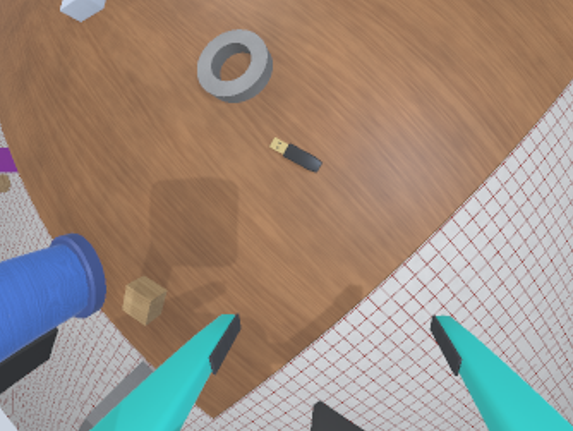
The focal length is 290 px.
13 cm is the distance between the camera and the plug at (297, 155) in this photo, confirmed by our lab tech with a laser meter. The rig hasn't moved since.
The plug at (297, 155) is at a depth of 13 cm.
